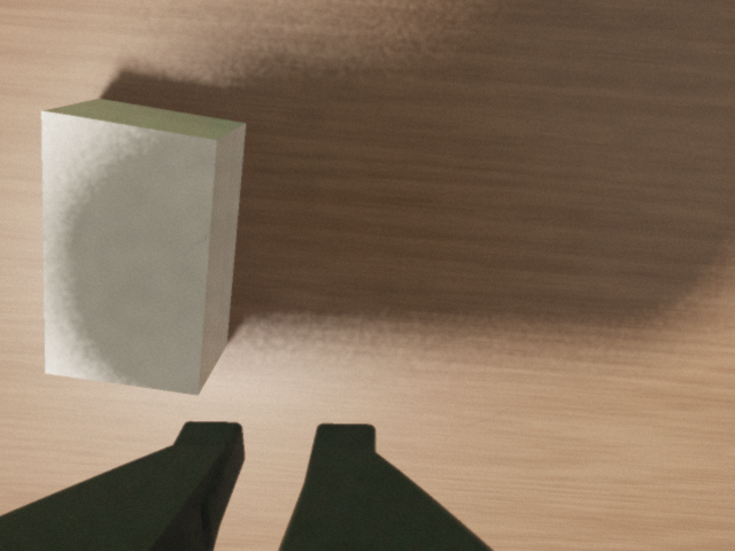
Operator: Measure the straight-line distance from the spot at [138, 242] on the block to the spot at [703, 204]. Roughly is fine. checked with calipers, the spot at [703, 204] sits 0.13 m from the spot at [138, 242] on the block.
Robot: 0.13 m
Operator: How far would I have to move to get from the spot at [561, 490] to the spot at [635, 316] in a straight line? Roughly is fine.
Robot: Approx. 0.06 m
